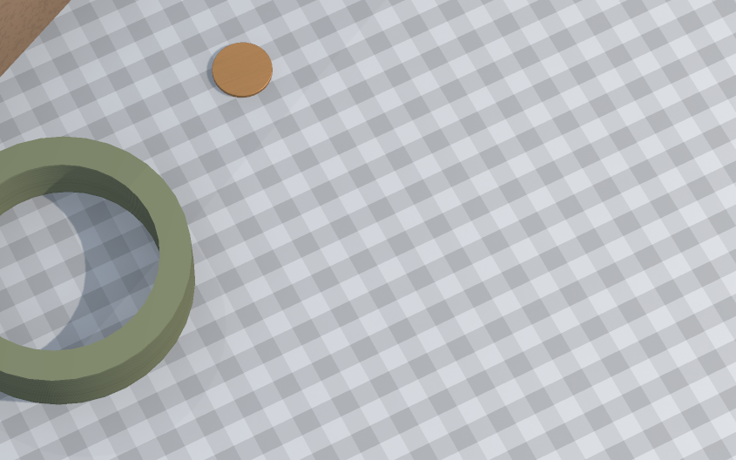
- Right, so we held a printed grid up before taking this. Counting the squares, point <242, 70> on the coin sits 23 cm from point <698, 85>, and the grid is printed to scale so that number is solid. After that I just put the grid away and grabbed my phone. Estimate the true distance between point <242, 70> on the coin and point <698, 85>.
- 23 cm
